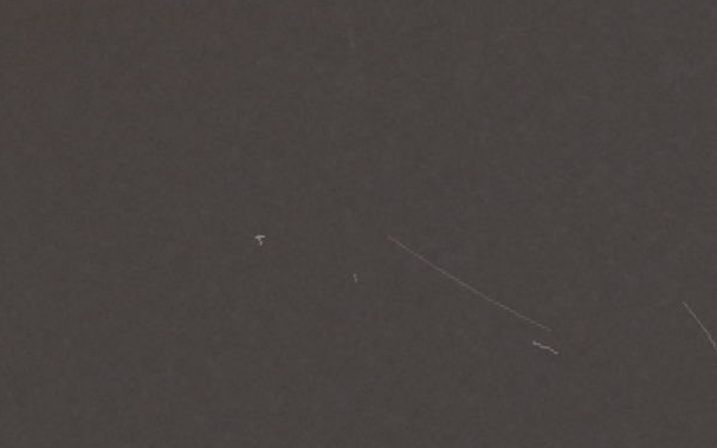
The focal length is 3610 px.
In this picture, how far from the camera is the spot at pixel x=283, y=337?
30.6 cm, roughly.
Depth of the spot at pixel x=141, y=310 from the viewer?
Estimated at 30.7 cm.
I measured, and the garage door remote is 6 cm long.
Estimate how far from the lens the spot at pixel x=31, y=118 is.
Looks like 31.2 cm.
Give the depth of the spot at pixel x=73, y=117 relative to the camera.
Around 31.2 cm.
